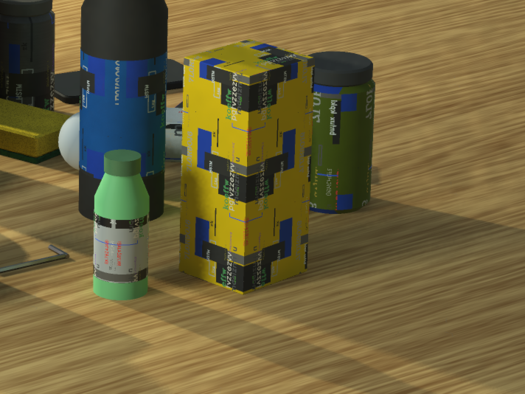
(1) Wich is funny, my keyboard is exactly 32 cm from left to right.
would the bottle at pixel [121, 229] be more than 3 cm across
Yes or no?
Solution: Yes.
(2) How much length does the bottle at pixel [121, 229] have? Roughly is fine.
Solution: 12 cm.
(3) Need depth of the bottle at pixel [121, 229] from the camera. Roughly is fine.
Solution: 224 cm.
